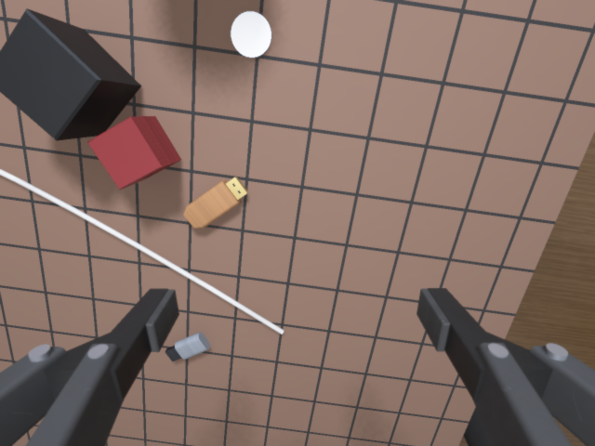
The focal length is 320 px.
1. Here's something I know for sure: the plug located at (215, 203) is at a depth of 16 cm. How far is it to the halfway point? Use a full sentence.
It works out to 8 cm.
